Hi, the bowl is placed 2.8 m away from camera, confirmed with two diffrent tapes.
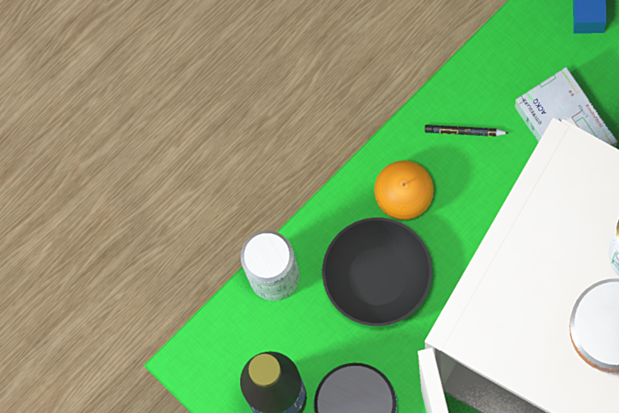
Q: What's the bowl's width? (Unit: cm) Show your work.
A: Distance ≈ 280.0 cm (from the question)
Endpoints: (322, 271), (431, 271)
Size in pixels = 431 - 322 = 109 px
Focal length ≈ 2910 px
Real size = distance × size in pixels / focal length = 280.0 × 109 / 2910 = 10.5 cm
